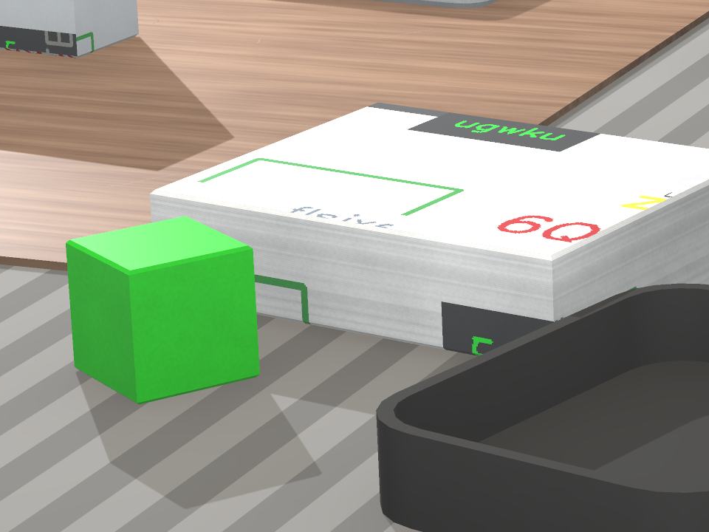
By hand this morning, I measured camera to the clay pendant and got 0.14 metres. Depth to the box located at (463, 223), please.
0.72 metres.

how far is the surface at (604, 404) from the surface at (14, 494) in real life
0.117 metres.

